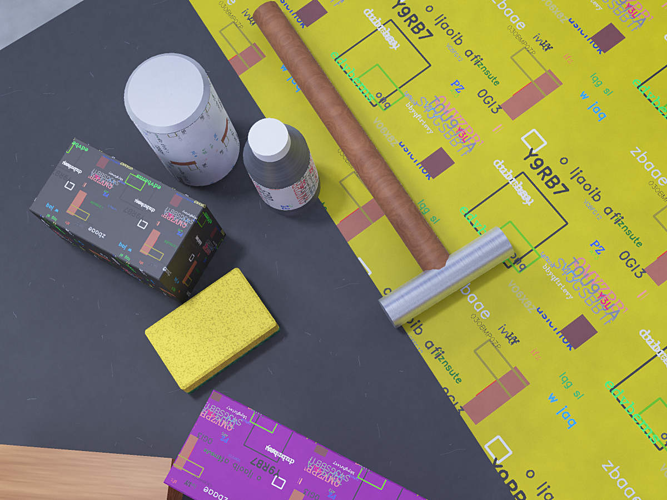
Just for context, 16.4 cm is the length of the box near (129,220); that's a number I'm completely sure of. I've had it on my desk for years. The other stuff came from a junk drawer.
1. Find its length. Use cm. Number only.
16.4
